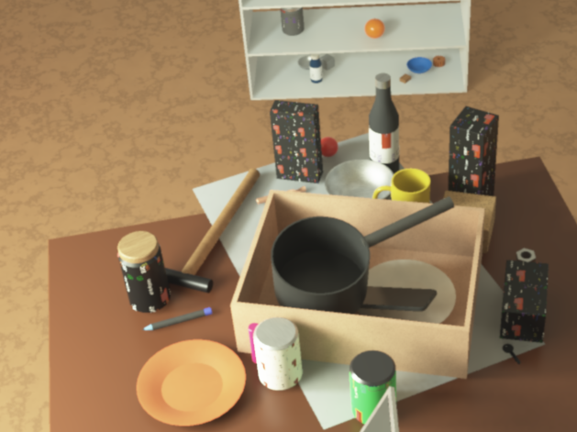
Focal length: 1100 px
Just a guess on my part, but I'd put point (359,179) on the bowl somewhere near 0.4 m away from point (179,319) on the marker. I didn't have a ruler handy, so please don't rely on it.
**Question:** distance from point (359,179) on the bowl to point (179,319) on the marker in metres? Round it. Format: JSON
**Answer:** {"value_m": 0.5}

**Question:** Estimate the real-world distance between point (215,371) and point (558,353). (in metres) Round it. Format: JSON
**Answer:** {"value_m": 0.6}

